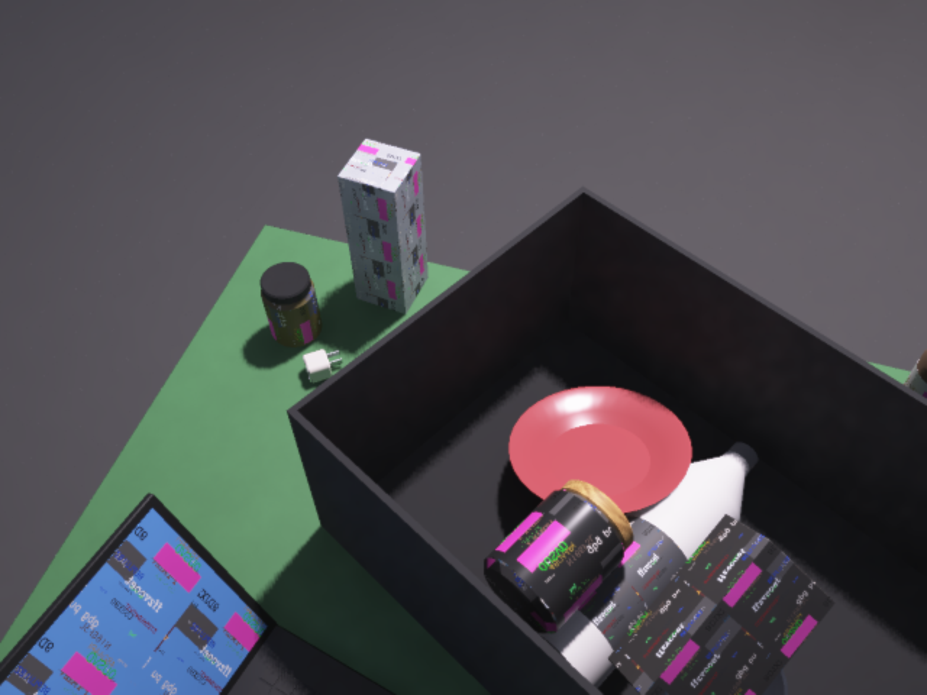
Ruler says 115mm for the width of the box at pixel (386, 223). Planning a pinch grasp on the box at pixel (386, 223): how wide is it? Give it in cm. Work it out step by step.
Actual size ≈ 11.5 cm (your figure)
No estimate is needed, so the answer is 11.5 cm.
